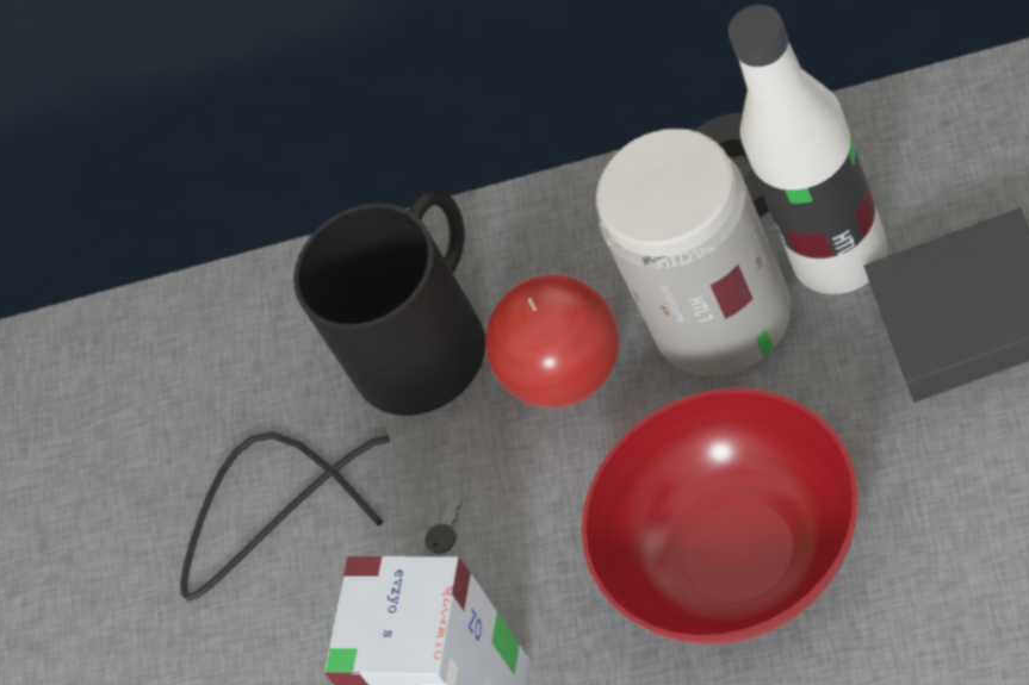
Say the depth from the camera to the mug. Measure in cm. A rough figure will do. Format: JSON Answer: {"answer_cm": 189}
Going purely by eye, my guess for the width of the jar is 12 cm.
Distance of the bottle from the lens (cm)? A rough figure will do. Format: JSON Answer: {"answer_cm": 172}
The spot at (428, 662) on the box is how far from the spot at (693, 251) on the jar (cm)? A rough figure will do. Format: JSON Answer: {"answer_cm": 28}
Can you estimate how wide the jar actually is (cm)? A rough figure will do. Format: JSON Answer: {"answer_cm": 8}
